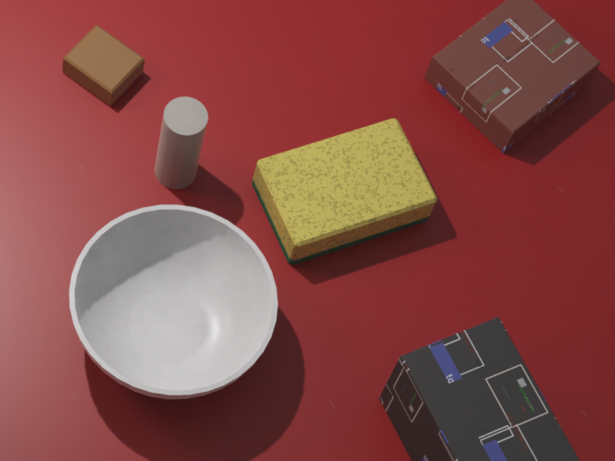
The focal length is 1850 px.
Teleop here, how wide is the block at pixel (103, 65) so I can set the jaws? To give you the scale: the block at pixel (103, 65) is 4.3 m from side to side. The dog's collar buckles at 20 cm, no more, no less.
It looks closer to 4.3 cm, so I'd double-check that 4.3 m.
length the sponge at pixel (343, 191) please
10.1 cm.
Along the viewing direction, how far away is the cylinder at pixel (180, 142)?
111.1 cm.
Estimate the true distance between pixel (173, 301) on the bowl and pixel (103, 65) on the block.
16.4 cm.
